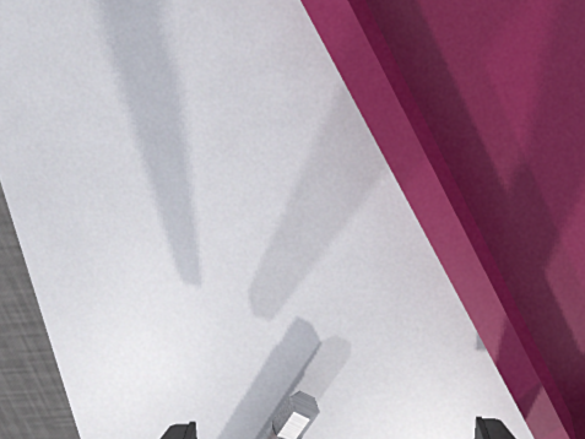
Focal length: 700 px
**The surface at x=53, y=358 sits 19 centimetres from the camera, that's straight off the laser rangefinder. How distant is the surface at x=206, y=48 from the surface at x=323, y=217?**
~4.3 centimetres.

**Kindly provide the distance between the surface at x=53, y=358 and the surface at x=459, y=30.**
~13.4 centimetres.

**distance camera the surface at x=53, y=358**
19 centimetres.

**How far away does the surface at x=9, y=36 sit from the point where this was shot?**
~14.6 centimetres.

